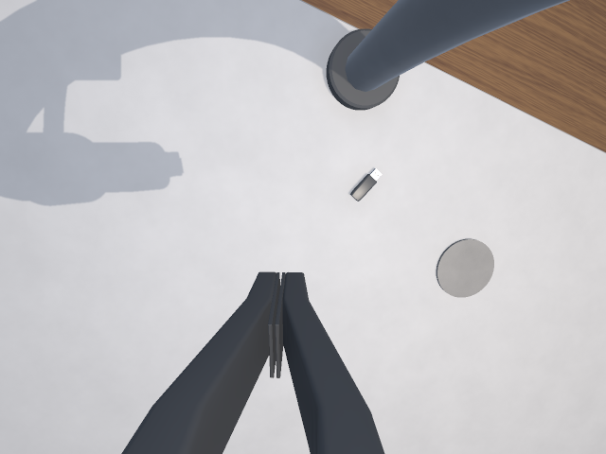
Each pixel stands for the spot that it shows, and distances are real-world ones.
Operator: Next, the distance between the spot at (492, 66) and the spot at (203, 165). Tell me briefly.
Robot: It comes to 115.2 cm.
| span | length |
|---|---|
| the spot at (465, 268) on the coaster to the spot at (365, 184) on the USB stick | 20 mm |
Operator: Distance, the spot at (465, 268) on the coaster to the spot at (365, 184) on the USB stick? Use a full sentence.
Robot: I think there's been a mix-up: it looks like 20.5 cm, not 20 mm.
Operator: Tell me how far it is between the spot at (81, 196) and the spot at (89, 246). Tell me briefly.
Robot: roughly 6.4 cm
